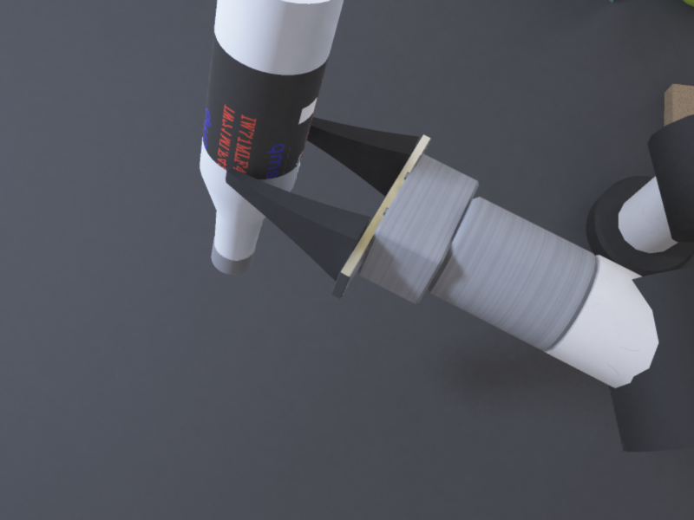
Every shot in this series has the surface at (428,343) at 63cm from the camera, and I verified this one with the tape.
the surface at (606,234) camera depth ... 62cm
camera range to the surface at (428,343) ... 63cm
